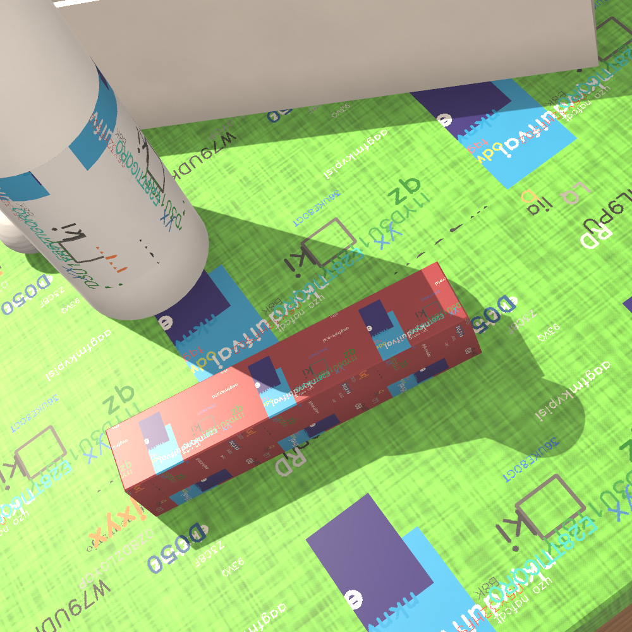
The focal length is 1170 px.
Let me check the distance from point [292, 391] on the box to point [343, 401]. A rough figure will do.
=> 0.03m
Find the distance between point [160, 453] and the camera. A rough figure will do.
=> 0.61m
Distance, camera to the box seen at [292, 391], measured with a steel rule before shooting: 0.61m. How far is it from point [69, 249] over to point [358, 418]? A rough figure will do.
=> 0.18m
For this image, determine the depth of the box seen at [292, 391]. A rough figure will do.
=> 0.61m
